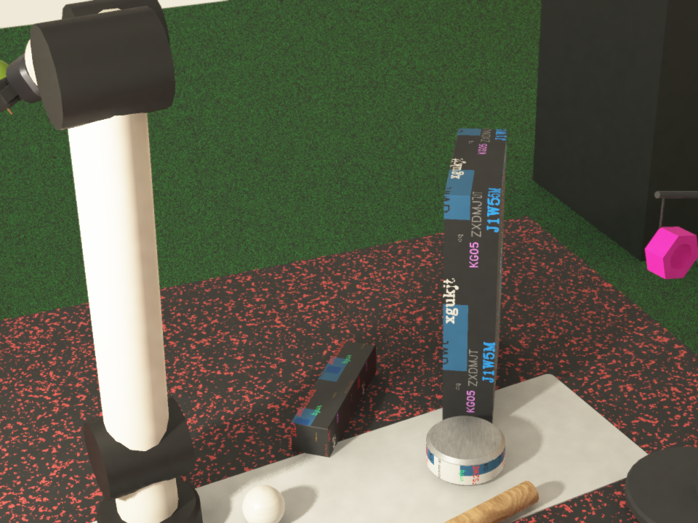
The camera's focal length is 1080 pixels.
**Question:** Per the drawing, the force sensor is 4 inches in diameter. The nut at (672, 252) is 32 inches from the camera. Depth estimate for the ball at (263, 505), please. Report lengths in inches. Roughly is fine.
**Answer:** 39 inches

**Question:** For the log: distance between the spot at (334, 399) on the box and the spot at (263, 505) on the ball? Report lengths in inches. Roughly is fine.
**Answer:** 7 inches

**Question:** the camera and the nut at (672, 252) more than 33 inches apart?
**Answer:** no

